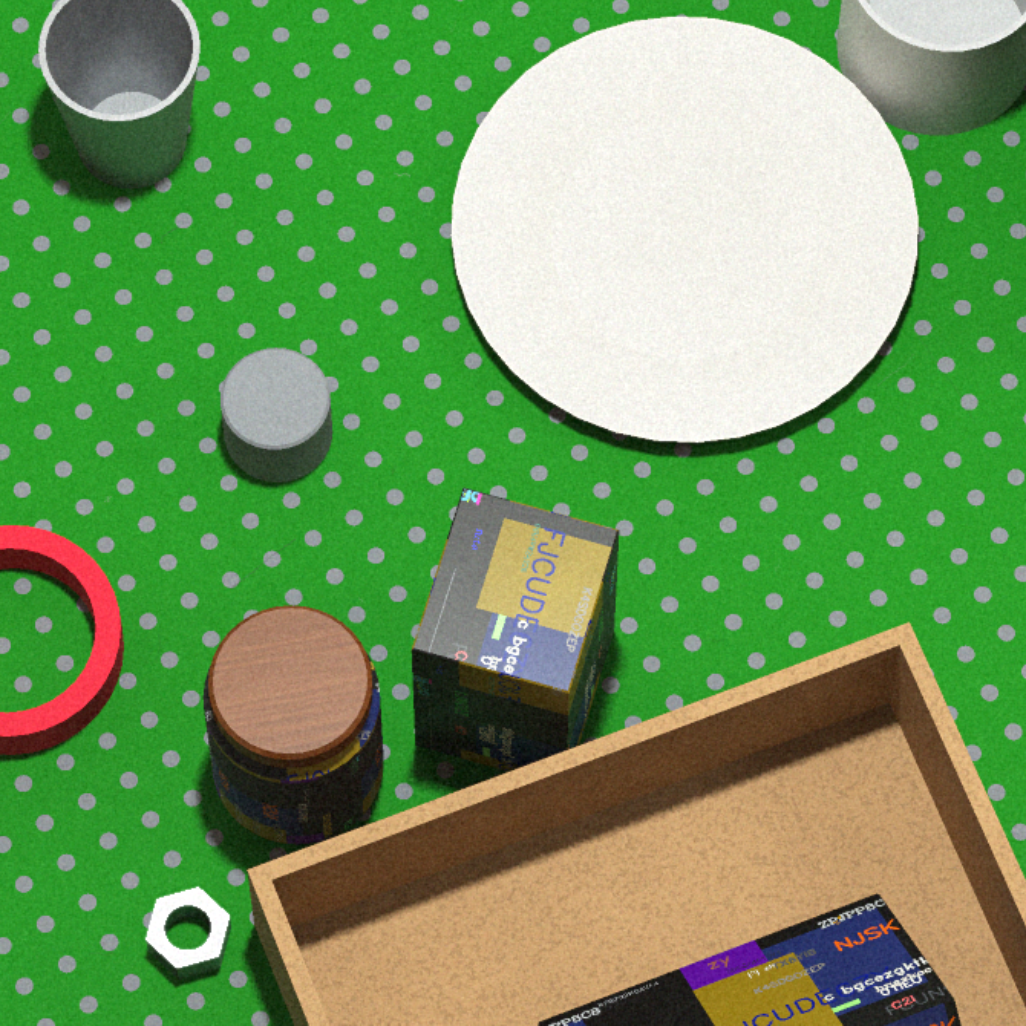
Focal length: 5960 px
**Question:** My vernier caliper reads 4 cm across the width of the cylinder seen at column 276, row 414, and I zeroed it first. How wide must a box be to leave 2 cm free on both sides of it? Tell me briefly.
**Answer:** That comes to 8 cm.

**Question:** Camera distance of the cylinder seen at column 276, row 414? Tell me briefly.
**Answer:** 223 cm from the camera.

